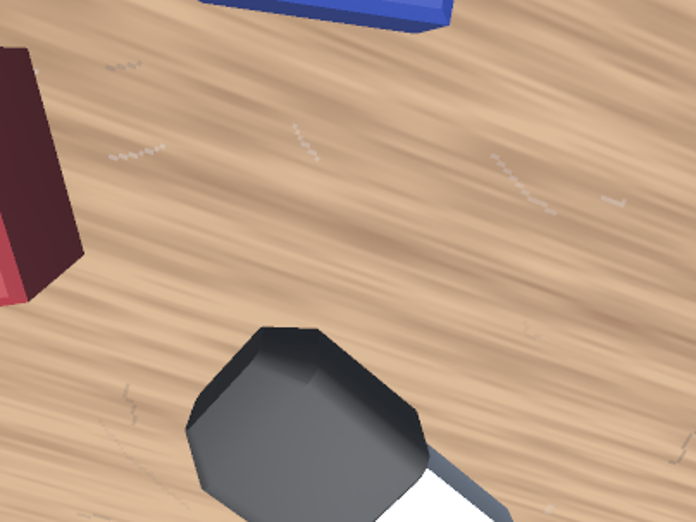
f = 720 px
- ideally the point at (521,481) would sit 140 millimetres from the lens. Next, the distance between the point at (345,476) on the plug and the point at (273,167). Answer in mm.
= 39
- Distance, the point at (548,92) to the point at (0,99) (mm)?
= 62
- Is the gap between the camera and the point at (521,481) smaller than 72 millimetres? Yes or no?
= No
